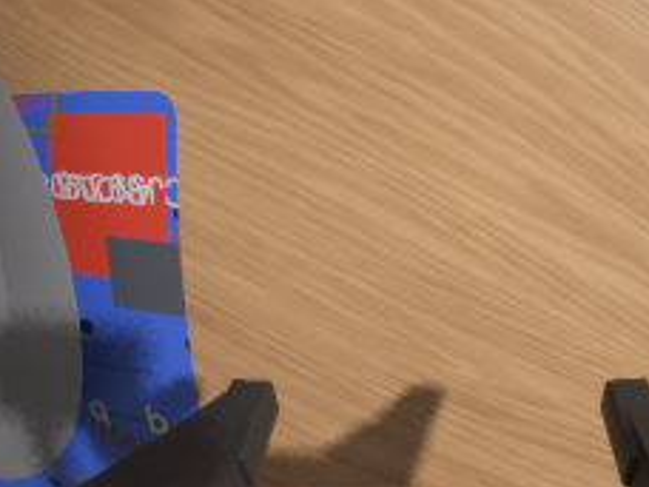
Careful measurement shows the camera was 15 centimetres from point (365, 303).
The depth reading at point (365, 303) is 15 centimetres.
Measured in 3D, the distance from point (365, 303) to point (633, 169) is 7.9 centimetres.
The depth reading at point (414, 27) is 12.4 centimetres.
